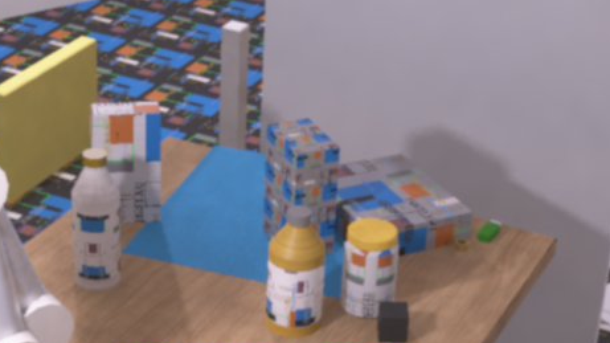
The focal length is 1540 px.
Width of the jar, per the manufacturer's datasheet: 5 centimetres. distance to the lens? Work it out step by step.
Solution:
True span ≈ 5.0 cm (your figure)
Edges: (342, 266), (395, 270)
Apparent span = √((395 - 342)² + (270 - 266)²) = 53 px
Depth = focal length · true span / apparent span = 1540 · 5.0 / 53 = 145.3 cm
